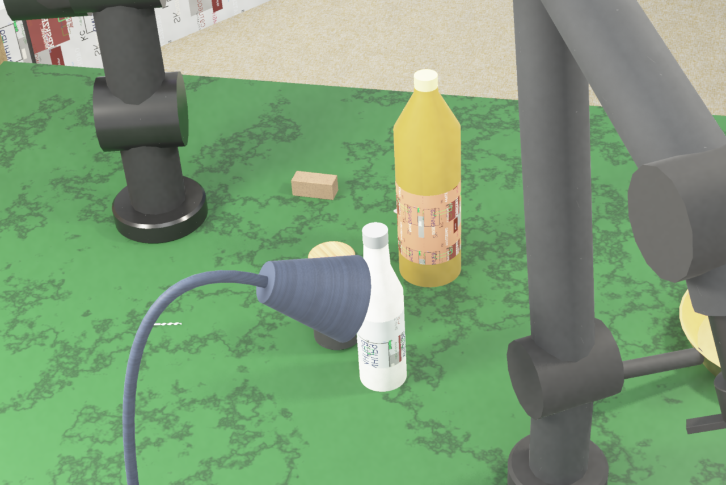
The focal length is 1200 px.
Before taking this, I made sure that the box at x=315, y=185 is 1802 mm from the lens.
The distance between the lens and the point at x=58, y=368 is 1540 mm.
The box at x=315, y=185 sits 1802 mm from the camera.
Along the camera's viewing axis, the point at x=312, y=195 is 1814 mm out.
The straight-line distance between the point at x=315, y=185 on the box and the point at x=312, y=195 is 19 mm.
